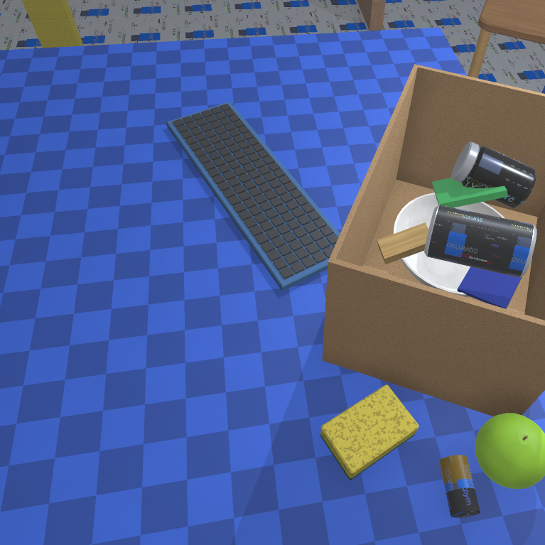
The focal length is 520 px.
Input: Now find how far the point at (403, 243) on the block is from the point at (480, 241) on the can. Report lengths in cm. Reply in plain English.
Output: approx 11.3 cm
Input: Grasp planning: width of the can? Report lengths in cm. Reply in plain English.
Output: Something like 6.4 cm.
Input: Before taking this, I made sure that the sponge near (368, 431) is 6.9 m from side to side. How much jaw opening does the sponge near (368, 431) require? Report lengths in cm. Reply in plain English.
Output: Roughly 6.9 cm. The 6.9 m figure must have the wrong number or unit.
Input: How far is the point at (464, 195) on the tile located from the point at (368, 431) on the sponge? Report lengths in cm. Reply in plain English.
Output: It comes to 35 cm.
